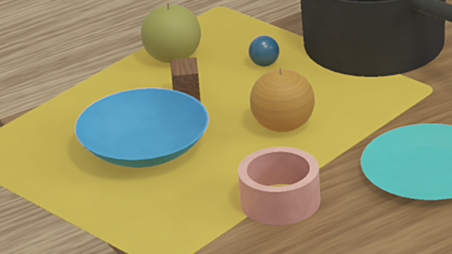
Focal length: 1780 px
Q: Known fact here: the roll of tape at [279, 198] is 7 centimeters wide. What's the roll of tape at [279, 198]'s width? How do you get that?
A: Physical span = 7.0 cm, as given
Answer: 7.0 cm
